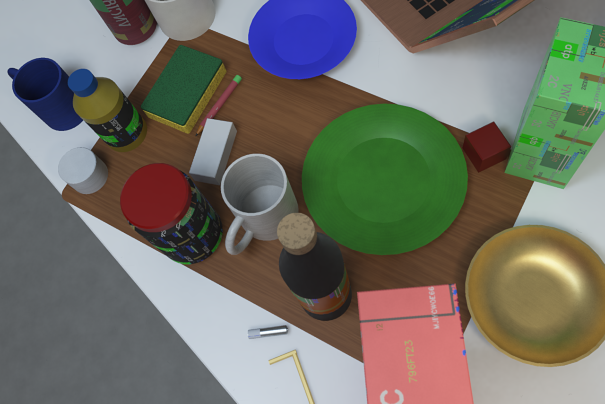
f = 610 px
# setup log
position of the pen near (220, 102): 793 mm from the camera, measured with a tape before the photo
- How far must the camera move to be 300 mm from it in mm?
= 493
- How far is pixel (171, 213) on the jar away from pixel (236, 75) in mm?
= 269
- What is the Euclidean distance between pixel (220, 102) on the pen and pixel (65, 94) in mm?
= 196
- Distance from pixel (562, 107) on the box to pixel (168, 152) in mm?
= 475
